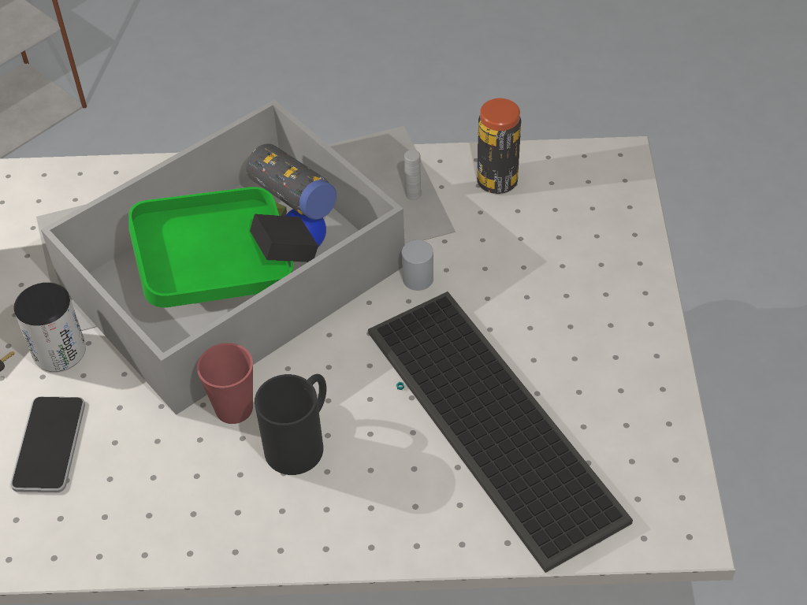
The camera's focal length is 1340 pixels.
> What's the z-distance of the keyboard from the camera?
1.73 m
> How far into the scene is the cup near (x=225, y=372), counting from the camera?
1.77 m
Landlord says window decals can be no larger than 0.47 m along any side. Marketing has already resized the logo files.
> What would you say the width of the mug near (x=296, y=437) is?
0.08 m
